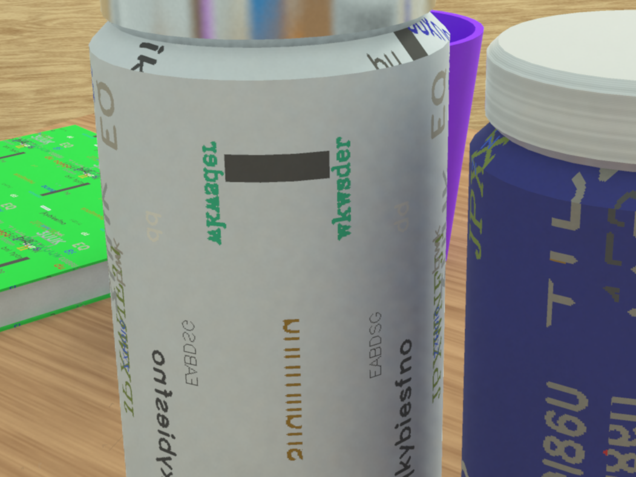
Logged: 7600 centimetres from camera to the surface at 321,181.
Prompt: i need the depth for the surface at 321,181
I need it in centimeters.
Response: I think there's been a mix-up: it looks like 24 centimetres, not 7600 centimetres.

